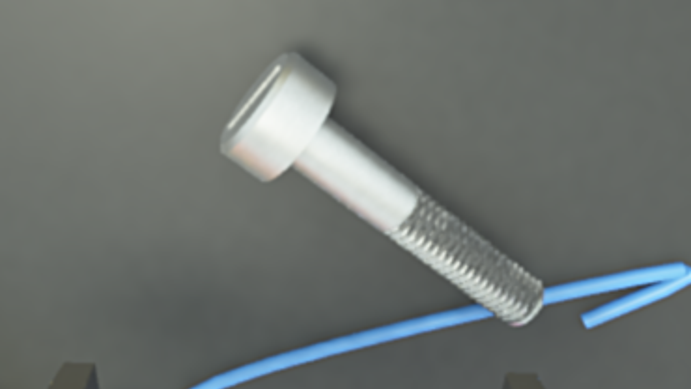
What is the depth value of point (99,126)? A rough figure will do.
Approx. 19 cm
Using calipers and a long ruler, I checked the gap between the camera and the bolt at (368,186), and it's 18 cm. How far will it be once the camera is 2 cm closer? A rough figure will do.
16 cm
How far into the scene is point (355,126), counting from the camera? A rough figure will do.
Approx. 20 cm
